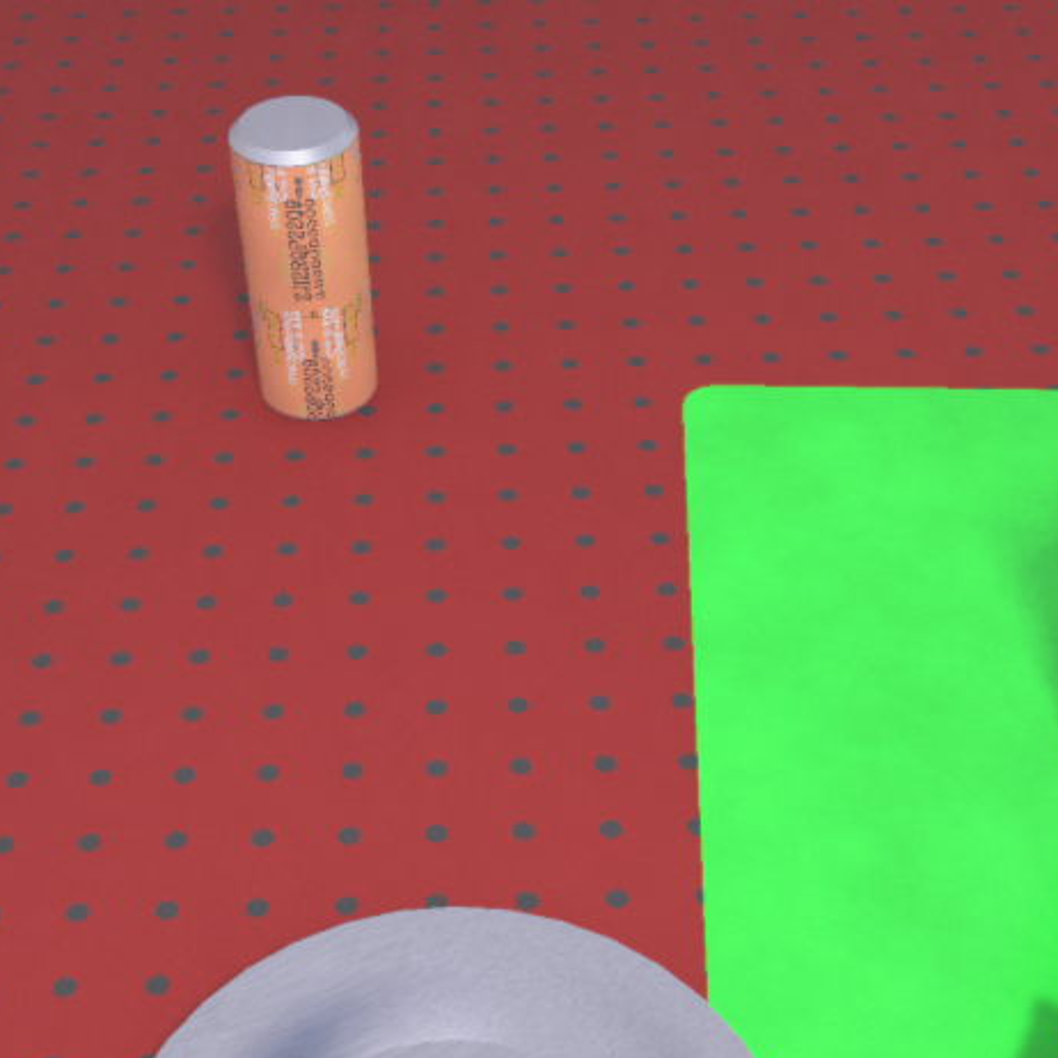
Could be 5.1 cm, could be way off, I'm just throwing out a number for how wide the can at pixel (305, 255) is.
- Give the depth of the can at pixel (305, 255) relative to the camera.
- about 74.9 cm
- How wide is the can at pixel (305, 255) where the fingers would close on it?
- about 5 cm
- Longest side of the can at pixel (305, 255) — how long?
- about 13.9 cm
